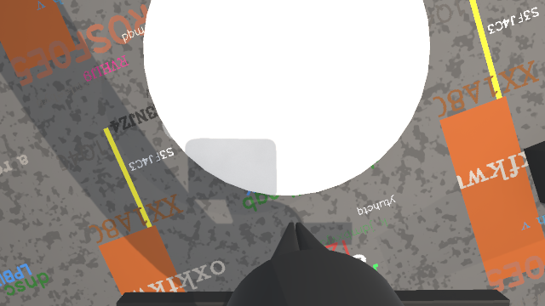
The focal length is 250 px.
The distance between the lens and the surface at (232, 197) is 23 centimeters.
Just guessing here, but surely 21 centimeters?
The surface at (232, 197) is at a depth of 23 centimeters.
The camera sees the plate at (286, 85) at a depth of 22 centimeters.
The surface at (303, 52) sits 21 centimeters from the camera.
